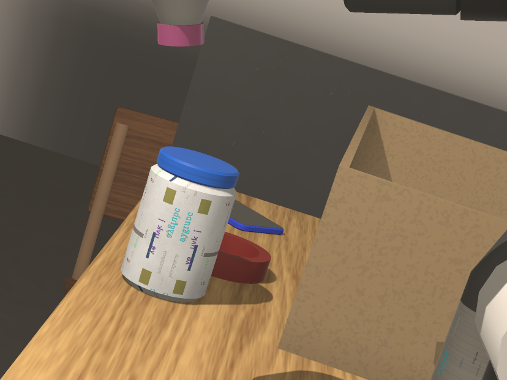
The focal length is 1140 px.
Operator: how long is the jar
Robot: 137mm
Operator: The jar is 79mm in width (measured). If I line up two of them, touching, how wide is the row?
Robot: 158mm
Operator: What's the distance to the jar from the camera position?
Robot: 1008mm
